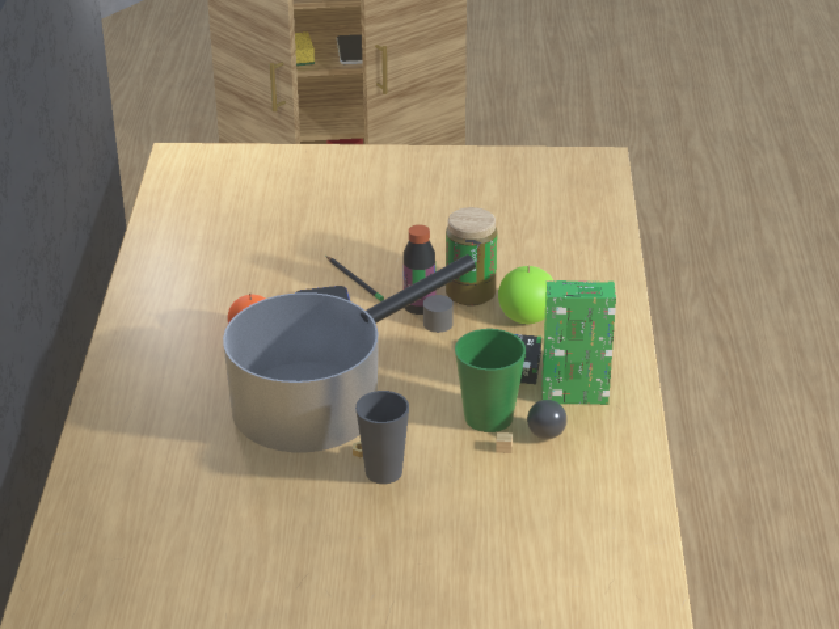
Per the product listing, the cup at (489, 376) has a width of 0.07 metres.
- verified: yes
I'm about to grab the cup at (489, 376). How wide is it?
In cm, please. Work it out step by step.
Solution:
True size: about 7.0 cm (your figure)
No estimate is needed, so the answer is 7.0 cm.
